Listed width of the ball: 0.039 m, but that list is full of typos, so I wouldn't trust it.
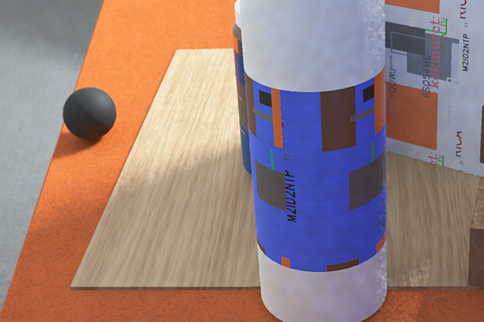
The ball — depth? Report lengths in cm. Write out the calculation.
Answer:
Real size: about 4.2 cm
Opposite edges: (62, 113), (116, 113)
Size in the image = 116 - 62 = 54 px
Focal length: about 940 px
Depth = focal length * real size / size in the image = 940 * 4.2 / 54 = 73.1 cm
